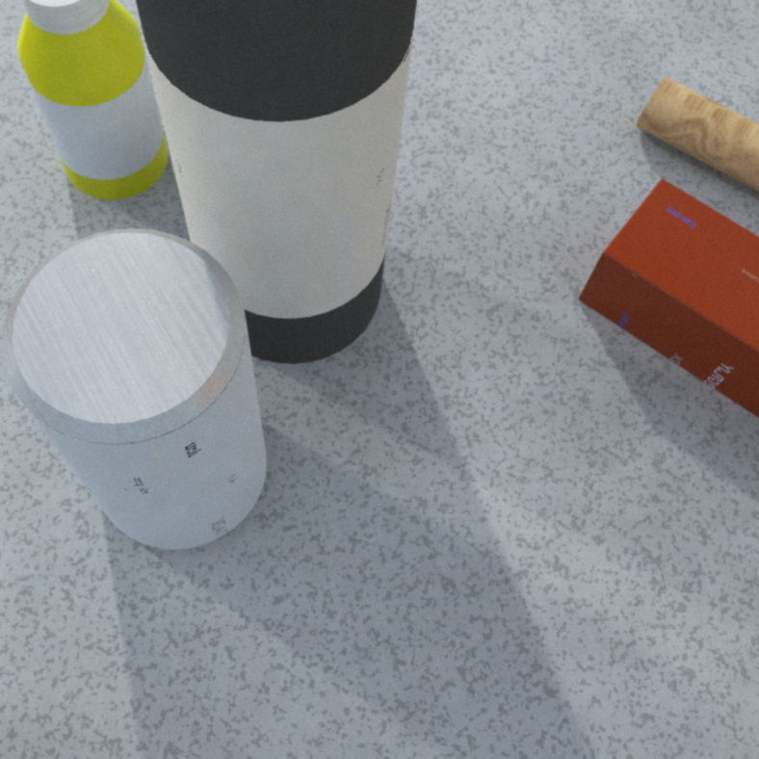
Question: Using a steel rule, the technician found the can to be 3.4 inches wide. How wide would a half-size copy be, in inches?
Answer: 1.7 inches.

